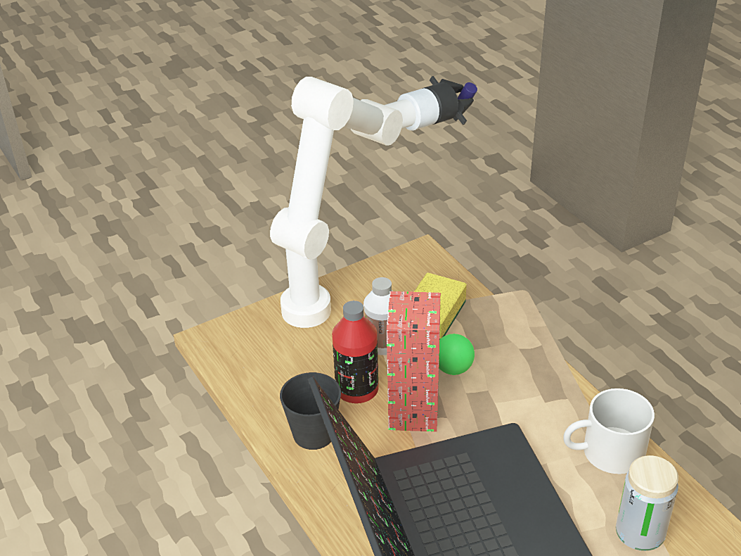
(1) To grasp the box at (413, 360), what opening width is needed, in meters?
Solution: ~0.07 m.
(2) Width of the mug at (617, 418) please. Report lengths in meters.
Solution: ~0.1 m.
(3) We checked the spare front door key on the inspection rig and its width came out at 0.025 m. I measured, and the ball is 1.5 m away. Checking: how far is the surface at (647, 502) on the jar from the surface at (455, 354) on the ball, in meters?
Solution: ~0.37 m.
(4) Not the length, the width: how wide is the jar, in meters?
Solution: ~0.06 m.
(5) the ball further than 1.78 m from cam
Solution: Nope.
